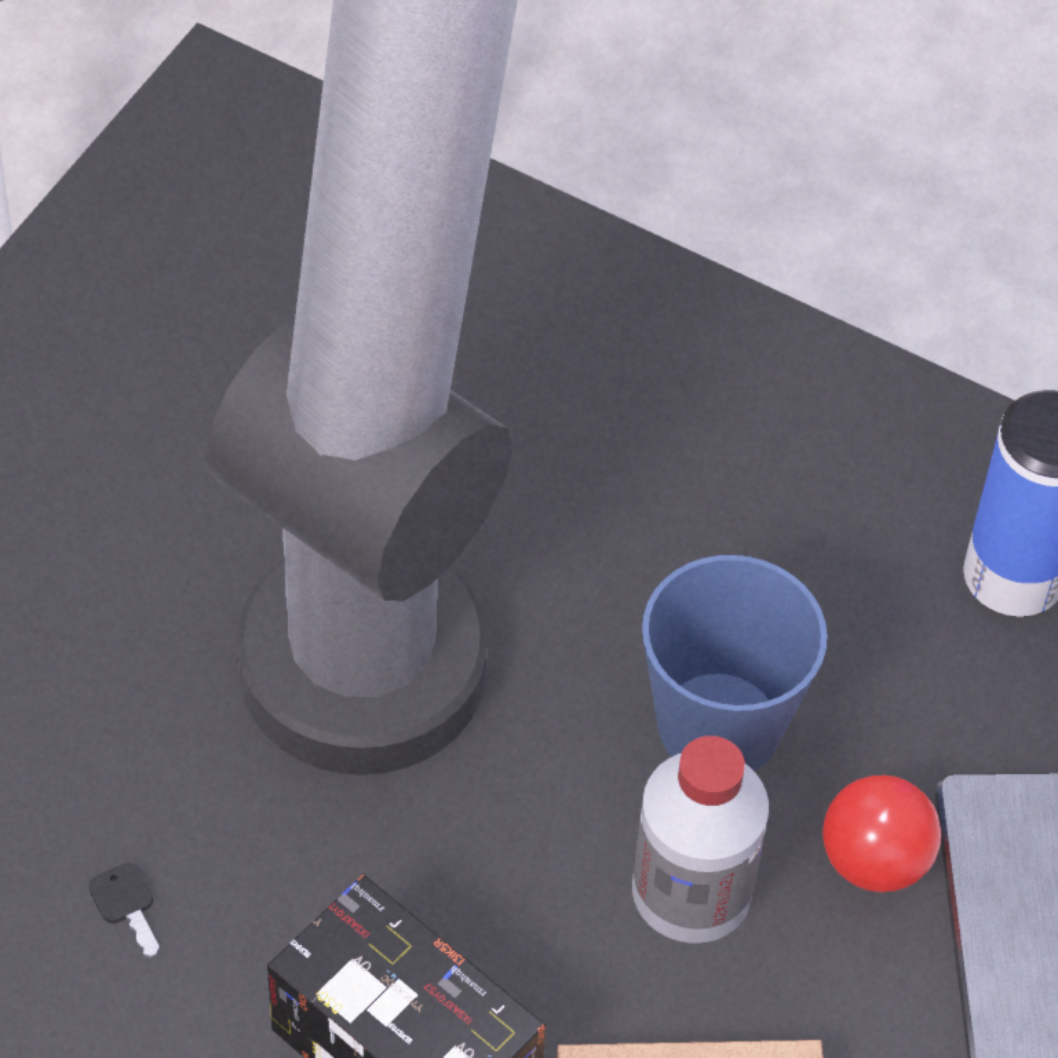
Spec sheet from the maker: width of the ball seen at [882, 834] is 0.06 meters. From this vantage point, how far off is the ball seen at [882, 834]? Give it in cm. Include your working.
Actual span = 6.0 cm (as stated)
Edge pixels: (840, 792), (922, 873)
Span in the image = √((922 − 840)² + (873 − 792)²) = 115 px
Focal length ≈ 3260 px
Depth = focal length × actual span ÷ span in the image = 3260 × 6.0 ÷ 115 = 170.1 cm
